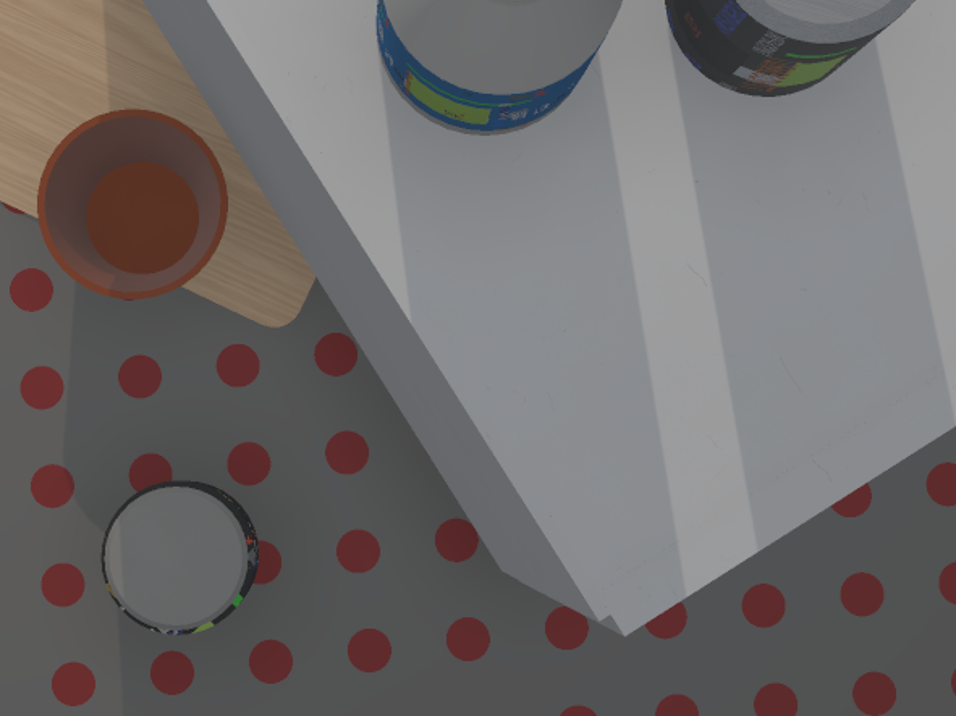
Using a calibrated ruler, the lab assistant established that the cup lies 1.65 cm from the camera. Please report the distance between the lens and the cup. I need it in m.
1.65 cm can't be right. It looks like about 1.65 m.
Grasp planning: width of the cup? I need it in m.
approximately 0.08 m
